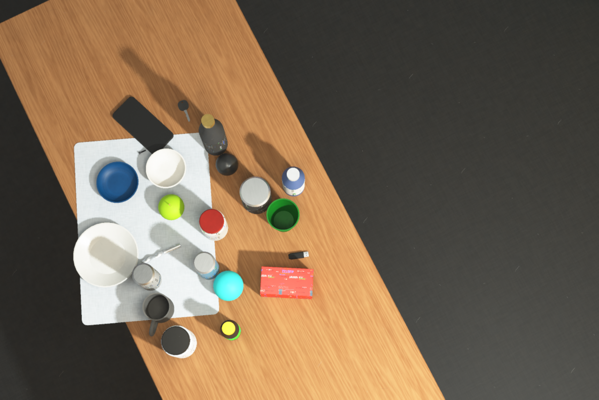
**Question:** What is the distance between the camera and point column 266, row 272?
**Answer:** 8.1 feet.

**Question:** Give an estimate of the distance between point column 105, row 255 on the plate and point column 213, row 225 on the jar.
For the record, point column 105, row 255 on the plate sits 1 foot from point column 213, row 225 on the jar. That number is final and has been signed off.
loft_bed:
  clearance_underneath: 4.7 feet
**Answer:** 1 foot.

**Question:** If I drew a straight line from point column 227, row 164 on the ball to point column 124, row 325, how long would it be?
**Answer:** 3 feet.

